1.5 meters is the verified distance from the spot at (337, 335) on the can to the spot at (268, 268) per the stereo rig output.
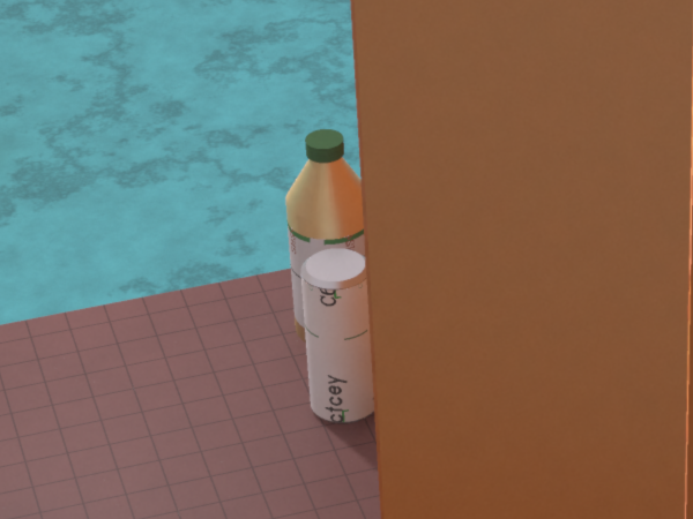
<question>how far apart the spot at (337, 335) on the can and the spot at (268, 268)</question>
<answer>1.5 meters.</answer>
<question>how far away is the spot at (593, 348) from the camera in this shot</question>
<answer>Around 1.66 meters.</answer>
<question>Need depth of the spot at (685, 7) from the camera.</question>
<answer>Around 1.52 meters.</answer>
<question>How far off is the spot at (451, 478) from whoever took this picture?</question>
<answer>Around 1.74 meters.</answer>
